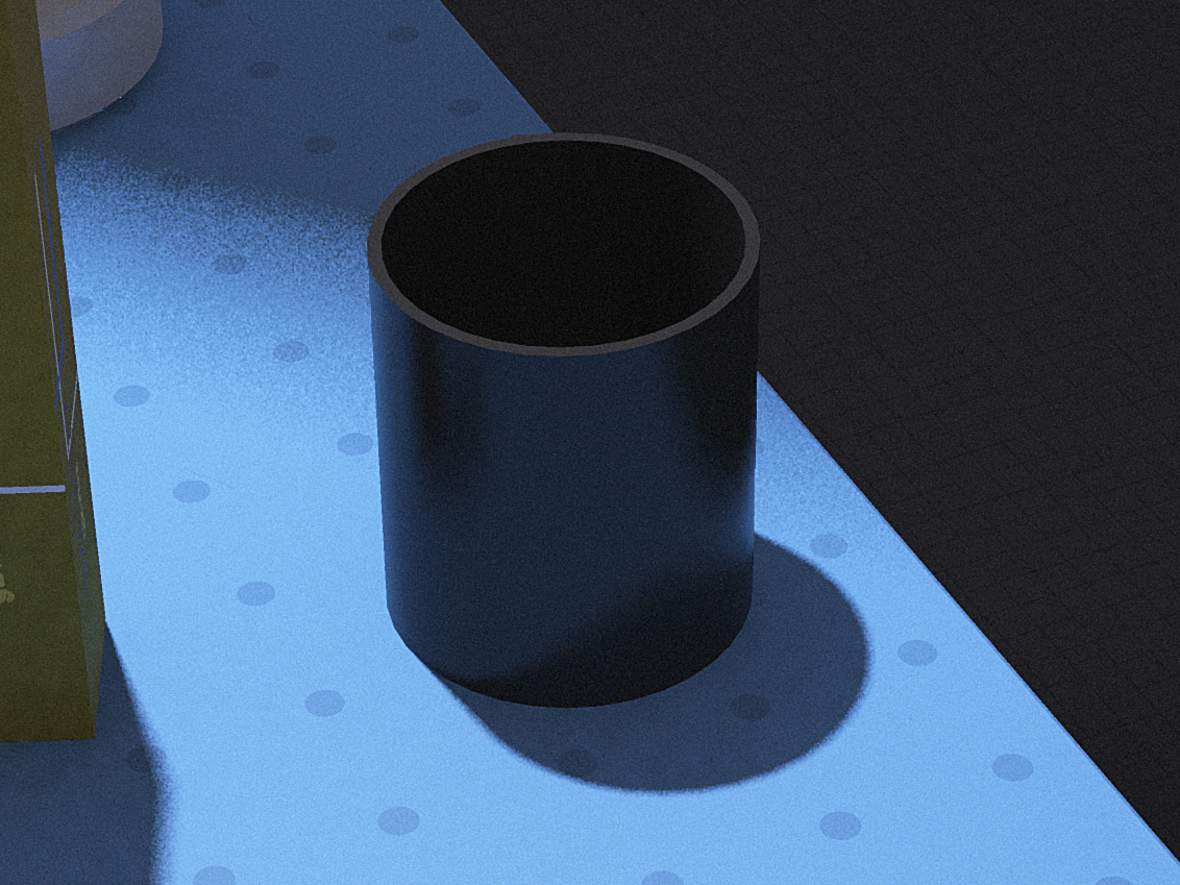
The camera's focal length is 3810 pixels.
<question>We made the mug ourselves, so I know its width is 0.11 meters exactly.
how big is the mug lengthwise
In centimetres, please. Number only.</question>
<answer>17</answer>
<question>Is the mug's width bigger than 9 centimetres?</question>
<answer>Yes.</answer>
